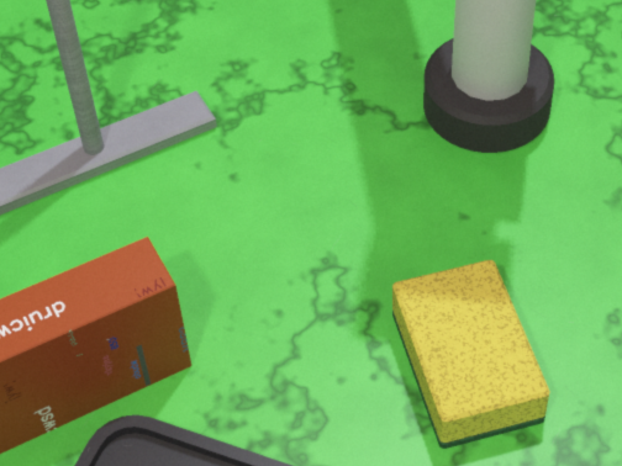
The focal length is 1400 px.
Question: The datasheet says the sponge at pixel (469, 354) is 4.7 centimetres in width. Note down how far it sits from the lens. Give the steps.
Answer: Physical span = 4.7 cm (given)
Opposite edges: (414, 372), (524, 332)
Span in the image = √((524 − 414)² + (372 − 332)²) = 117 px
Depth = focal length × physical span / span in the image = 1400 × 4.7 / 117 = 56.2 cm
